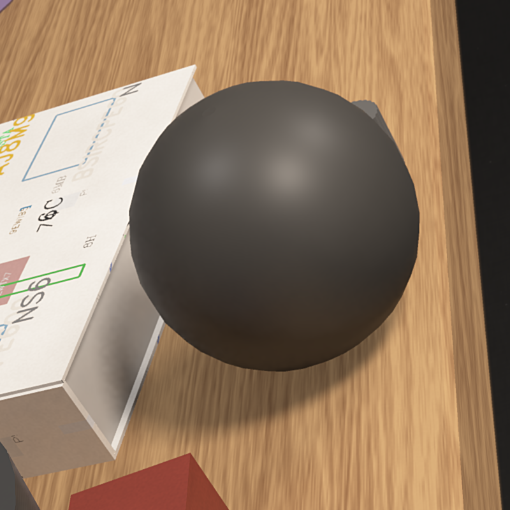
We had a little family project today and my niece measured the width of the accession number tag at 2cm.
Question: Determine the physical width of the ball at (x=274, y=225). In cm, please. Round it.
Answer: 6cm

